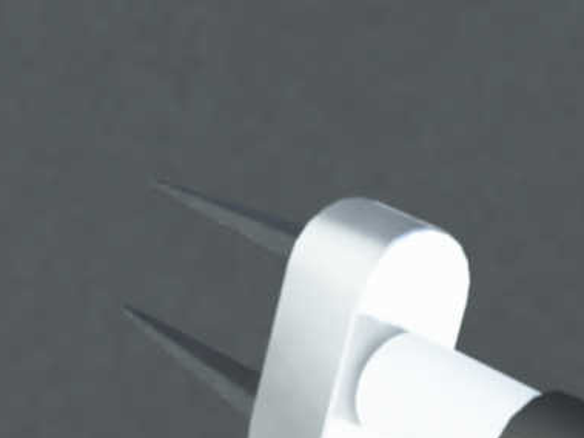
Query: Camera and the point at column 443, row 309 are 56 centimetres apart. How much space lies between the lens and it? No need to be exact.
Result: 56 centimetres
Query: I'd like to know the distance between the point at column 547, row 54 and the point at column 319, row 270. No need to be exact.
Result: Approximately 37 centimetres
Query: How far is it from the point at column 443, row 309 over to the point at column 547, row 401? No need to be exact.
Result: Approximately 7 centimetres
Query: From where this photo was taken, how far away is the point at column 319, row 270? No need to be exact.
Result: Approximately 55 centimetres
